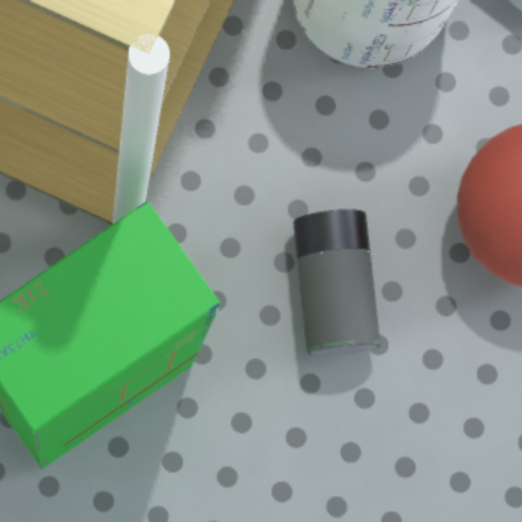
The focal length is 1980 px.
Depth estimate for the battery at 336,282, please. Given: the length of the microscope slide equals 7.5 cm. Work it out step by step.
Real size ≈ 6.4 cm
Edges: (328, 210), (344, 353)
Size in pixels = √((344 - 328)² + (353 - 210)²) = 144 px
Depth = focal length · real size / size in pixels = 1980 · 6.4 / 144 = 88.0 cm
